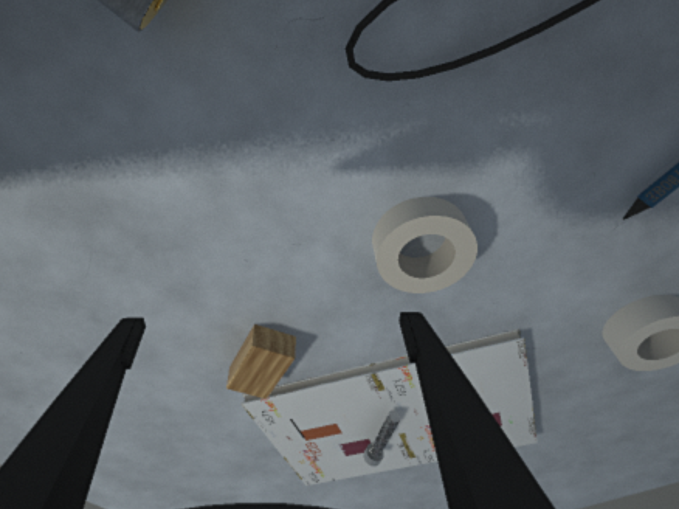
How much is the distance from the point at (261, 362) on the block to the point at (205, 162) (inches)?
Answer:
5.7
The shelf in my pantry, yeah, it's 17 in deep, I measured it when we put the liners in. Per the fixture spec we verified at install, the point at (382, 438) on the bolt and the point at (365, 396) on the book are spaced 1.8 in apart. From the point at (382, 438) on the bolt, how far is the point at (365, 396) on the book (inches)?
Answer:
1.8
